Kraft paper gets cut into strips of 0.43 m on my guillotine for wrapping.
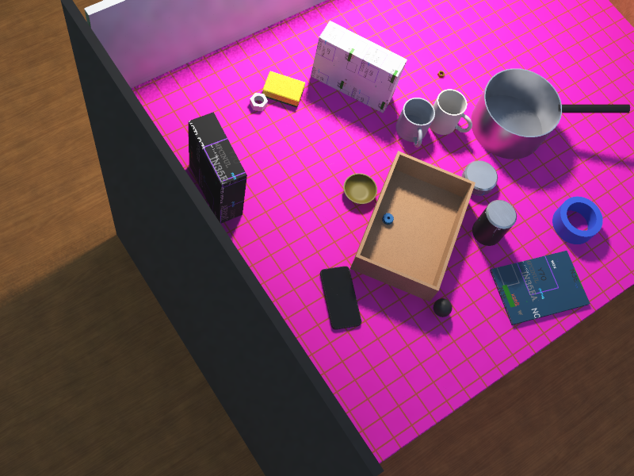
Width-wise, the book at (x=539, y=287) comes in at 0.14 m.
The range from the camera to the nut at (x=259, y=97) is 1.97 m.
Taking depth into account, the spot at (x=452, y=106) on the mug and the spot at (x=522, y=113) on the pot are 0.2 m apart.
